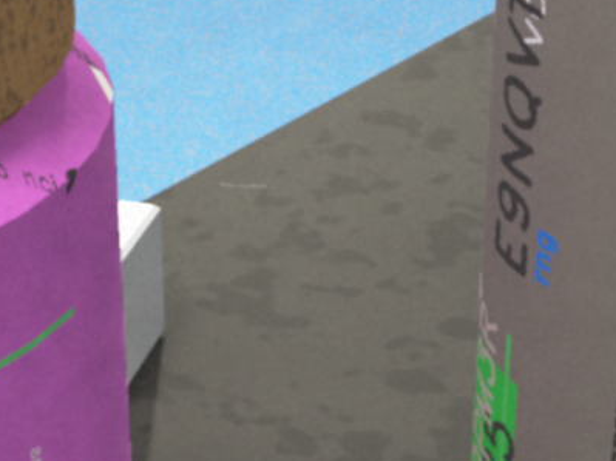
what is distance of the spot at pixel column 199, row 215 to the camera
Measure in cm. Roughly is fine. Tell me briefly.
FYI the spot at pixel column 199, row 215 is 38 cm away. Depth: 38 cm.
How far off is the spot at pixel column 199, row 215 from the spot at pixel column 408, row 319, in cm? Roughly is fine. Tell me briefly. Straight line: 5 cm.
